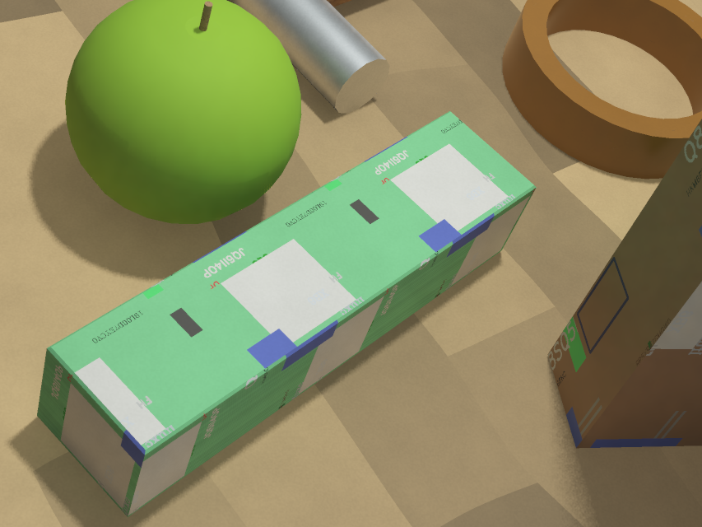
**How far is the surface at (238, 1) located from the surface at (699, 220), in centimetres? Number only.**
22.3

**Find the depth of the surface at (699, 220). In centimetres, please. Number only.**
37.1

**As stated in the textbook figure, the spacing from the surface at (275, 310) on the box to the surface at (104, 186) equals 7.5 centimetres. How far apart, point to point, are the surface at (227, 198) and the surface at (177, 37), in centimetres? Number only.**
5.3

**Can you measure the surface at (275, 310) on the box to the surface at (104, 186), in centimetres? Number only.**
7.5

